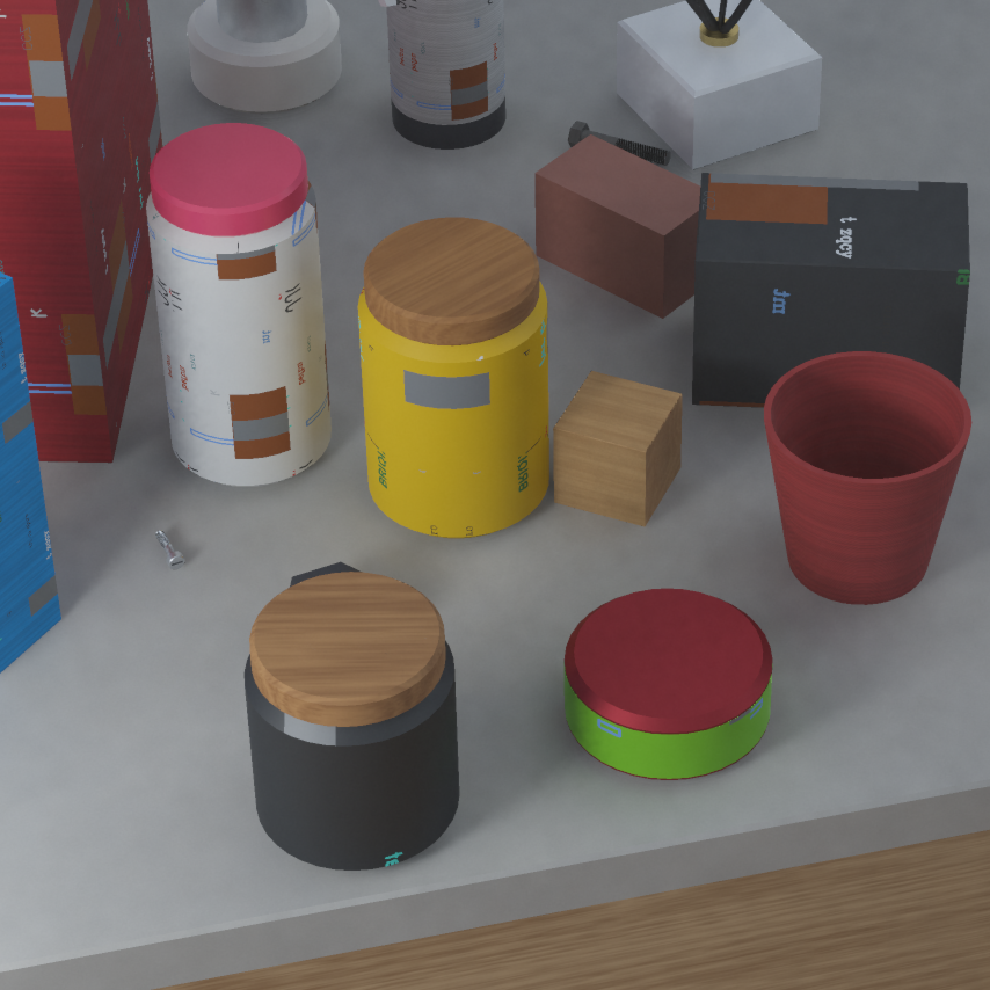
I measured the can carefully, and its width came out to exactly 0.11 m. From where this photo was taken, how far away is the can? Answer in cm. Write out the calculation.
Physical span = 11.0 cm (from the question)
Edges: (565, 683), (771, 683)
Span in the image = 771 - 565 = 206 px
Focal length ≈ 3350 px
Depth = focal length × physical span / span in the image = 3350 × 11.0 / 206 = 178.9 cm
